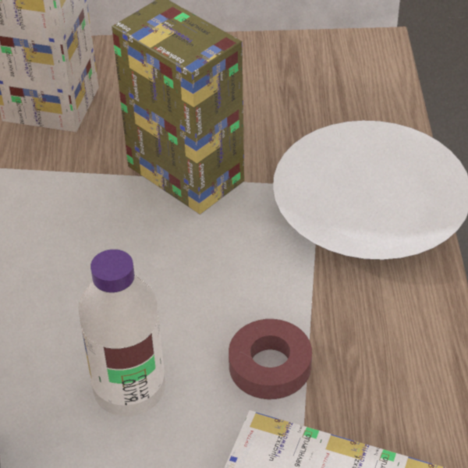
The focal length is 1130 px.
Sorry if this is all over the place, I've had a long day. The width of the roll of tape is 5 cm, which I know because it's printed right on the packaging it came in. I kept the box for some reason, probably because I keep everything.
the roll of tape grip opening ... 5 cm
